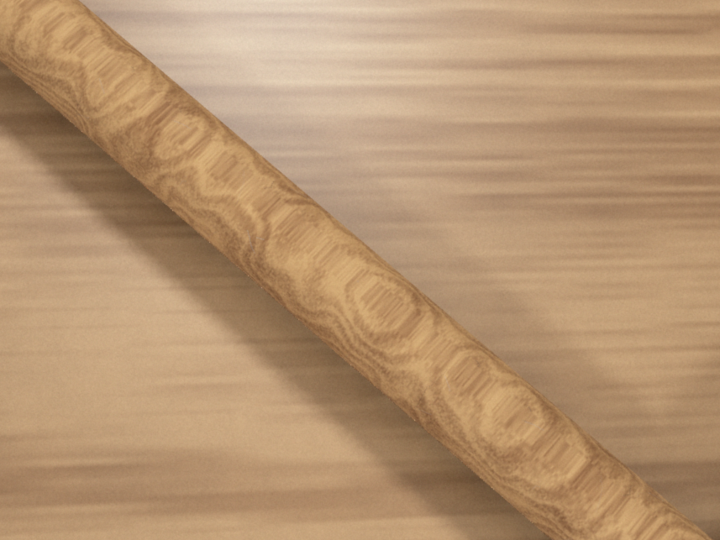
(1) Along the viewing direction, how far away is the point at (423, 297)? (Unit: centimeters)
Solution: 37 centimeters
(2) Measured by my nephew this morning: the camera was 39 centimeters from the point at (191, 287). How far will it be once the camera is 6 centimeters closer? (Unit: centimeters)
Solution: 33 centimeters
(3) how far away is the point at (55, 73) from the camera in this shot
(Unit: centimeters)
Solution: 38 centimeters
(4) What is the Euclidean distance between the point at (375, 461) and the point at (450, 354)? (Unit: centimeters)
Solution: 4 centimeters
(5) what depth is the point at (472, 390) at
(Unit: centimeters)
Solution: 36 centimeters
